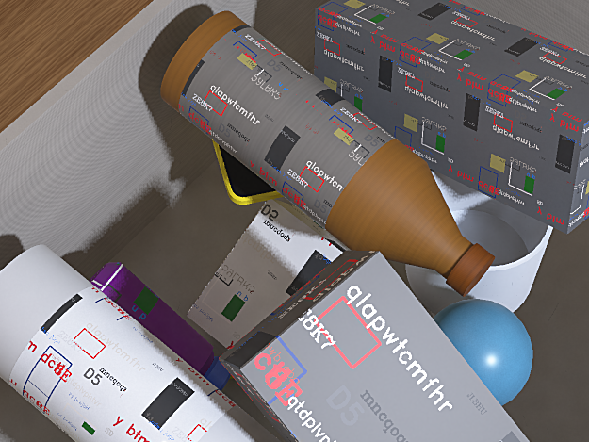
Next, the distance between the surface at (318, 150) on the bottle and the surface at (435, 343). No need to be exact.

14 cm

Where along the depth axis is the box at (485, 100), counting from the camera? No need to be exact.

84 cm

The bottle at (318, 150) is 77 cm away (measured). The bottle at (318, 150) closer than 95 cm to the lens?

Yes

